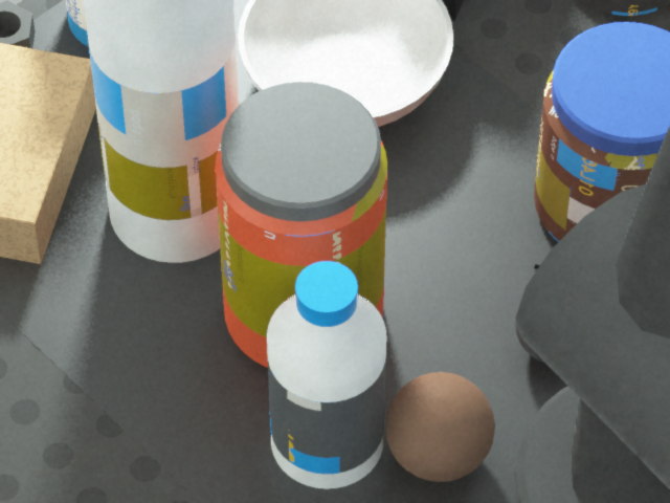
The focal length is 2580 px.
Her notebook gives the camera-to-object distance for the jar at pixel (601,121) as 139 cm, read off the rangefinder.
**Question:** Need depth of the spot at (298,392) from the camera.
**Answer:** The camera is separated from the spot at (298,392) by 132 cm.

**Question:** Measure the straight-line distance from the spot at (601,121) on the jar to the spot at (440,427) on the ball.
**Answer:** The segment joining the spot at (601,121) on the jar and the spot at (440,427) on the ball has a length of 19 cm.

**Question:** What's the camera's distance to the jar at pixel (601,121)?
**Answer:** The jar at pixel (601,121) is at a depth of 139 cm.

